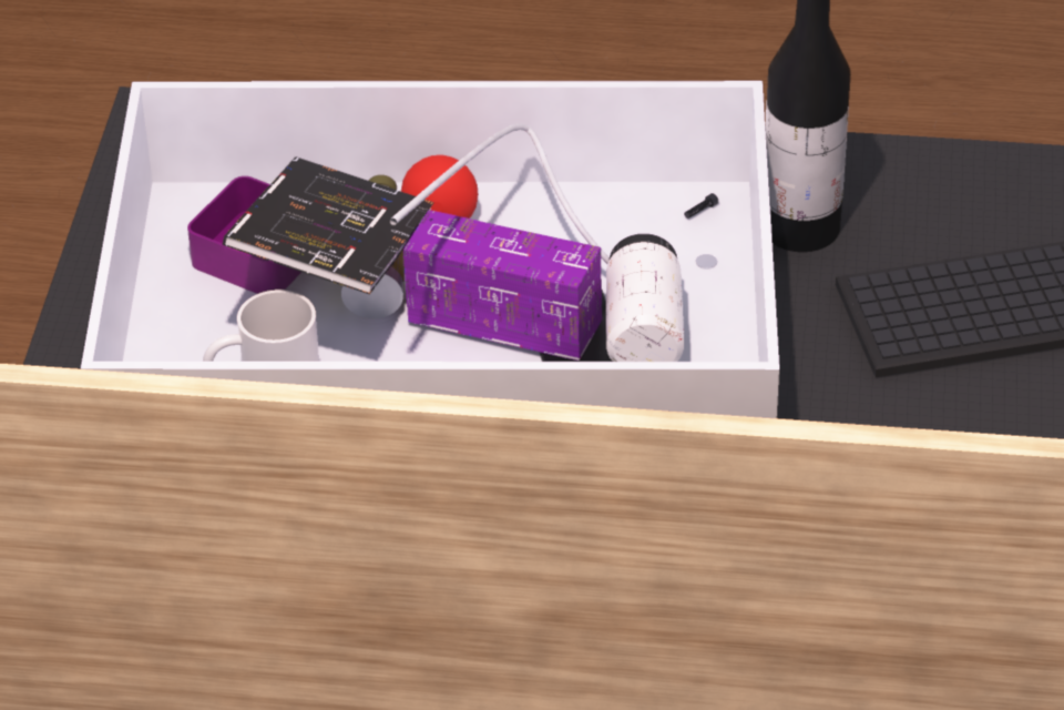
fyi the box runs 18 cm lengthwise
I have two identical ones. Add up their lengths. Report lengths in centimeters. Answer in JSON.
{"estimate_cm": 36}

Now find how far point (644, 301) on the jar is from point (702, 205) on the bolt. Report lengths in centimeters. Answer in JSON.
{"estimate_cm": 24}

